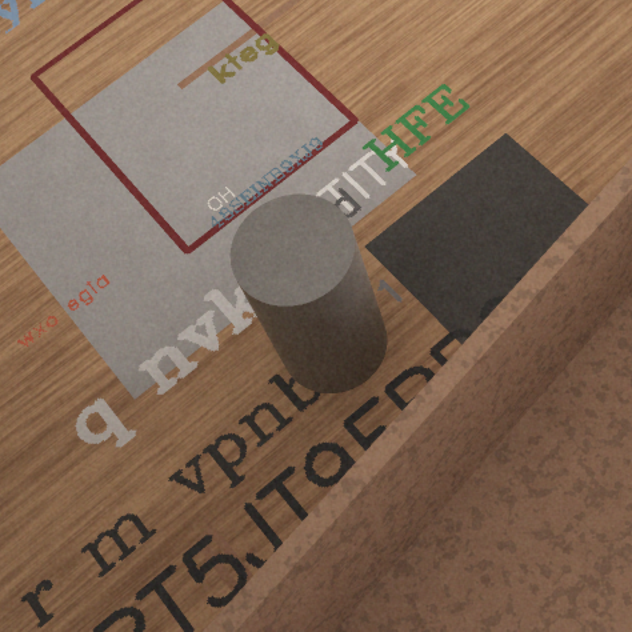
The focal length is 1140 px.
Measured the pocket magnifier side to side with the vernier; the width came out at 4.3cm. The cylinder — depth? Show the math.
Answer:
Physical span ≈ 3.5 cm
Endpoints: (258, 320), (365, 267)
Span in the image = √((365 - 258)² + (320 - 267)²) = 119 px
Distance from the camera = focal length · physical span / span in the image = 1140 · 3.5 / 119 = 33.5 cm
